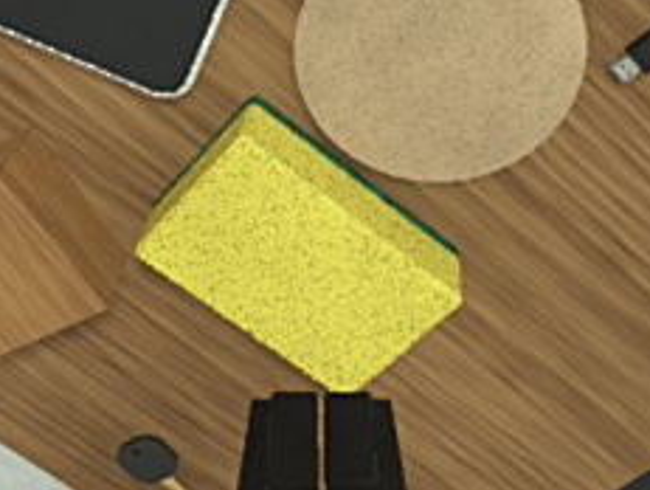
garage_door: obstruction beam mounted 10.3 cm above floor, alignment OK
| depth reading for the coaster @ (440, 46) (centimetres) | 34.3 |
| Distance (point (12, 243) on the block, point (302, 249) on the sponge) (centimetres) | 10.1 |
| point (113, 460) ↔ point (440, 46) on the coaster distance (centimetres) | 24.3 |
